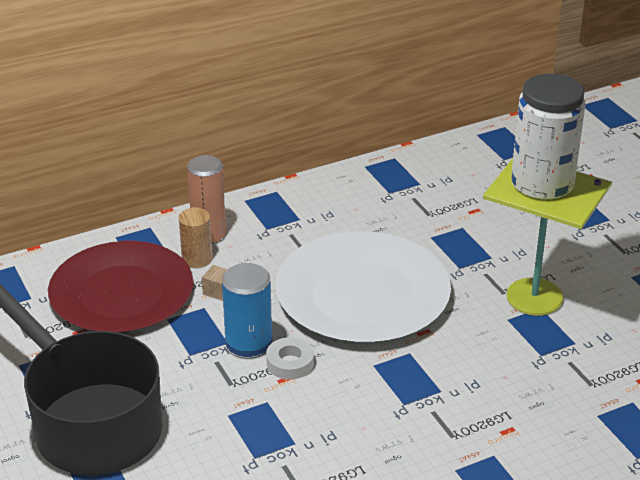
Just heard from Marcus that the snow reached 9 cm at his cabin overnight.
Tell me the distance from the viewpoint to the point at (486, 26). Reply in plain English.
Measured from the camera, the point at (486, 26) is 265 cm away.
